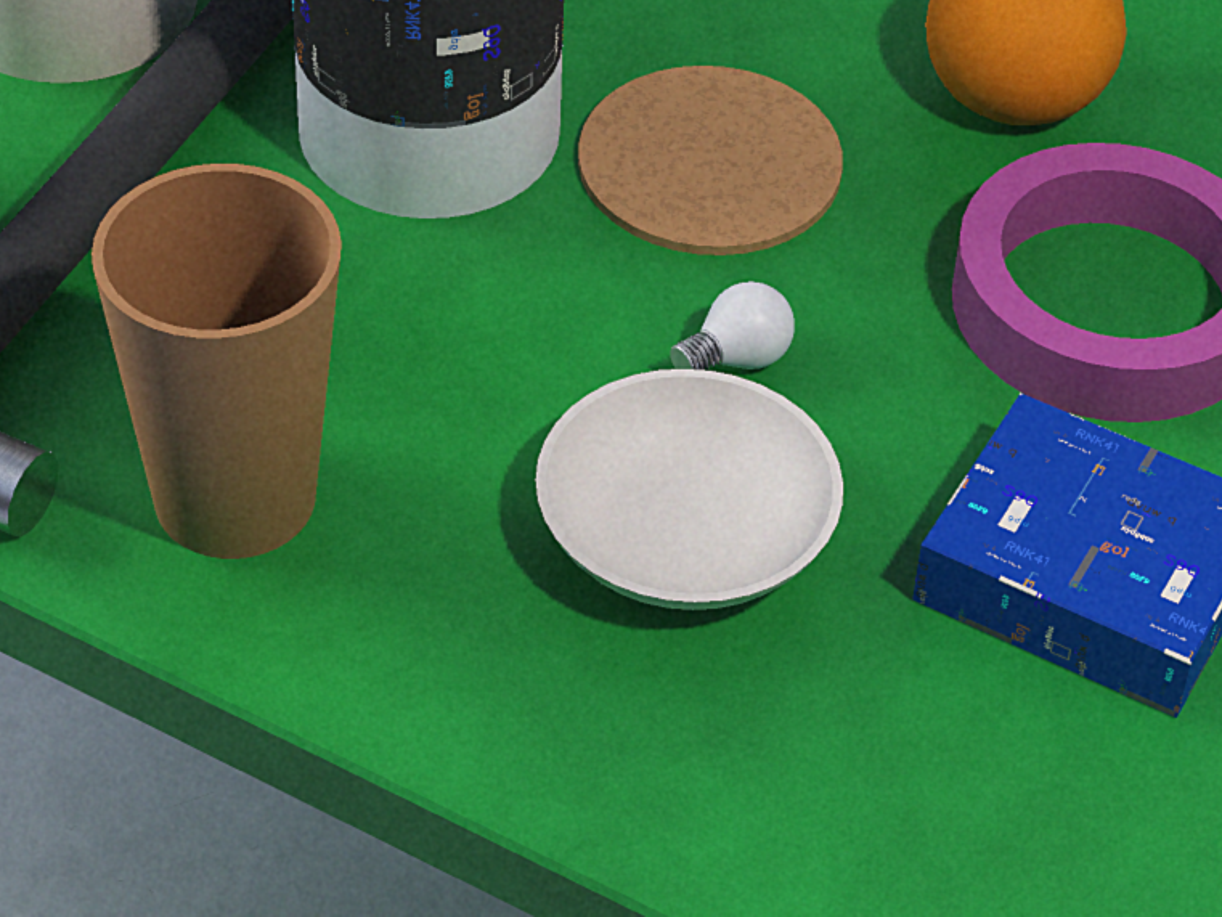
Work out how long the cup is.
11.7 centimetres

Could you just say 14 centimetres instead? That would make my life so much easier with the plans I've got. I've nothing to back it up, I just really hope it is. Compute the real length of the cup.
11.7 centimetres

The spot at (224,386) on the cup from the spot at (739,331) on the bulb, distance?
18.2 centimetres

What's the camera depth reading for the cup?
88.2 centimetres

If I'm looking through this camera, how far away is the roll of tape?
98.3 centimetres

